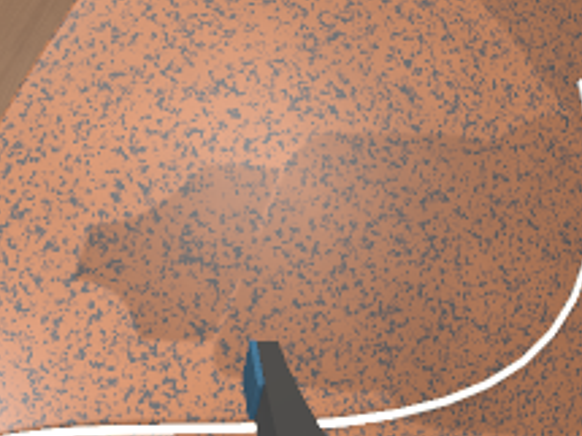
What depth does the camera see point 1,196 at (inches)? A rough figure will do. 6 in
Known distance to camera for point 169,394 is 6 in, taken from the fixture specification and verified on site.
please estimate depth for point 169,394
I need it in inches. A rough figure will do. 6 in
